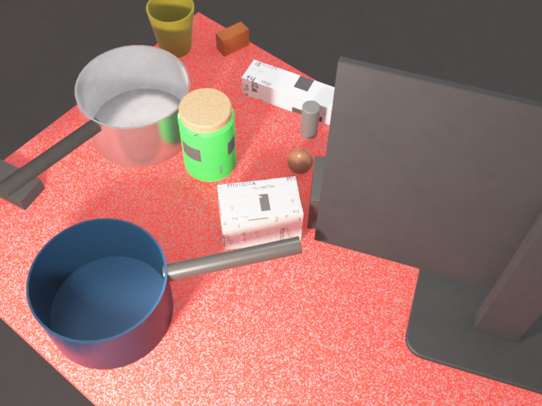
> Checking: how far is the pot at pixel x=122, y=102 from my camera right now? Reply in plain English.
It's roughly 1090 millimetres from the lens.
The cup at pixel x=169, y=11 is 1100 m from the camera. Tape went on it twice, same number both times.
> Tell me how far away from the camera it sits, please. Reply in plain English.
About 1142 millimetres, going by the photo. Is 1100 m a typo?
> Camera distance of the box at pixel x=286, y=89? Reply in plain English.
That's 1064 millimetres.
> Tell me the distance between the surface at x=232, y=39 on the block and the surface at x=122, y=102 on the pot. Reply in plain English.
Looks like 217 millimetres.
